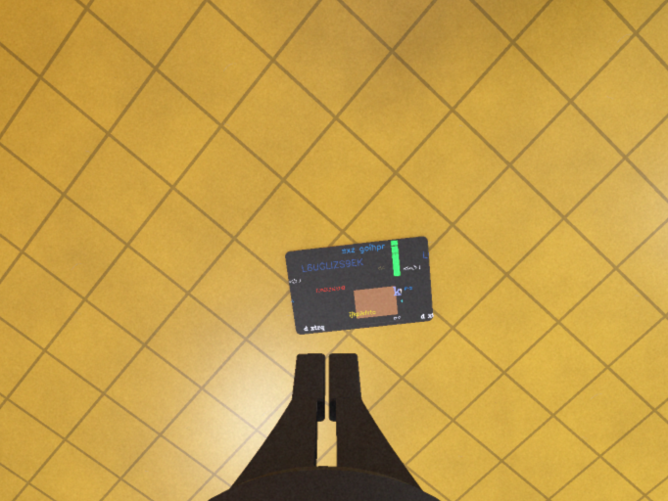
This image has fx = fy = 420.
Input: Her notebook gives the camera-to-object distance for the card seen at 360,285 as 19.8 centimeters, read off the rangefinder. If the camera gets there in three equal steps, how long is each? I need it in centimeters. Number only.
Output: 6.6
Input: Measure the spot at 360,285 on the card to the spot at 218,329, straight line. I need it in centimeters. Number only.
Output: 7.3
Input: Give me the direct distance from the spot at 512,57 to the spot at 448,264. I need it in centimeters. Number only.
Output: 9.3
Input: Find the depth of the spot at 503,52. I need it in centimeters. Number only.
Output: 17.7
